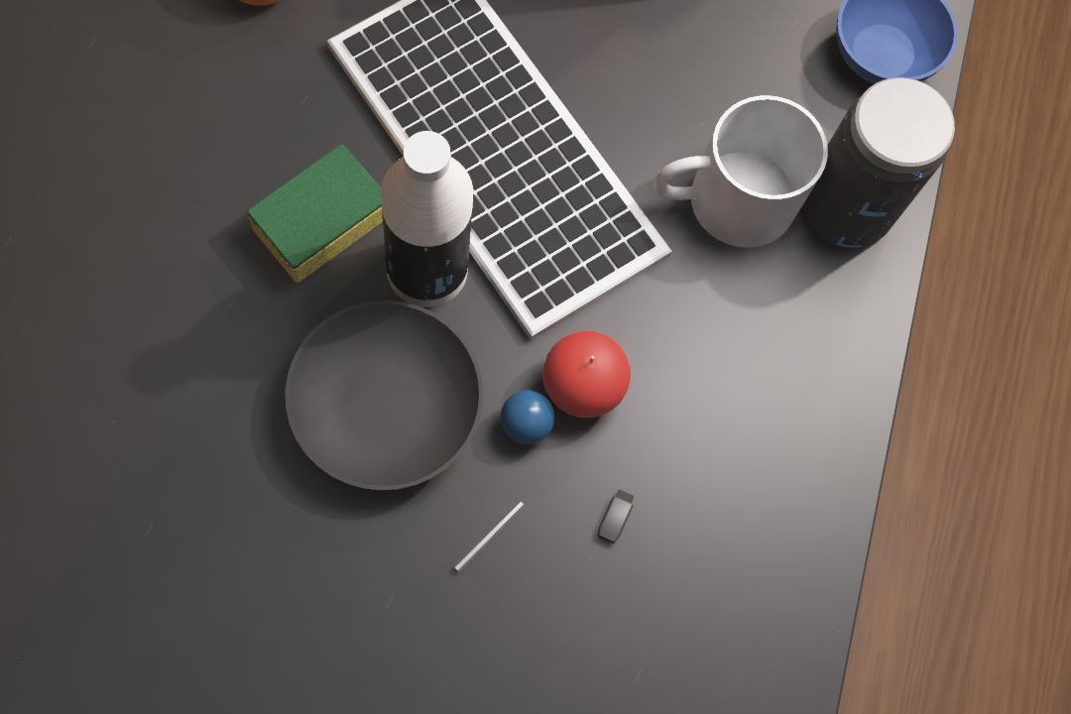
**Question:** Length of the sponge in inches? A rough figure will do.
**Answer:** 4

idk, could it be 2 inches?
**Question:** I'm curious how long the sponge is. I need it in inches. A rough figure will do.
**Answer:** 4

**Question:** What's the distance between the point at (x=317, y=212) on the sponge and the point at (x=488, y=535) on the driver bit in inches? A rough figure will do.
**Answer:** 11

